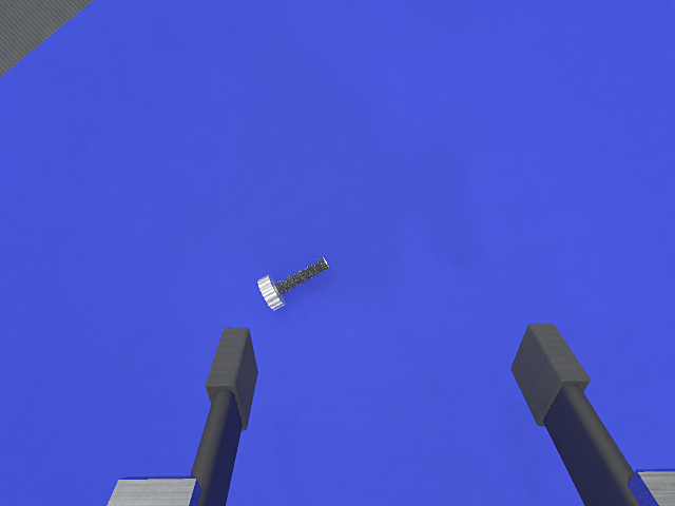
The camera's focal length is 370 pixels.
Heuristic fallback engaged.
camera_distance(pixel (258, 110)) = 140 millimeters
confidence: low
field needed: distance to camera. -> 179 millimeters
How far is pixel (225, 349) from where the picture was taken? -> 100 millimeters
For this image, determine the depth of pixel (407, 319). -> 152 millimeters
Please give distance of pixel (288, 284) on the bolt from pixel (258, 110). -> 89 millimeters
